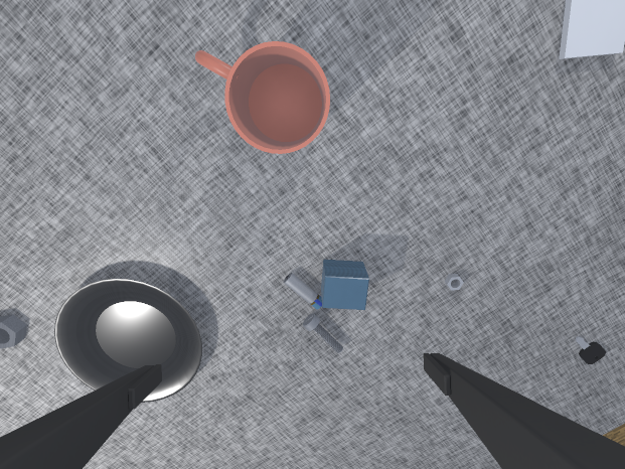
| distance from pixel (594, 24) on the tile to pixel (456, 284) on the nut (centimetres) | 27 |
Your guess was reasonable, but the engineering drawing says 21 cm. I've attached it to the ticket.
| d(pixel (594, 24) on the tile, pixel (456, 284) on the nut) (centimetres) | 21 |
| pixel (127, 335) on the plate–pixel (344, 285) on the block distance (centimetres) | 20 |
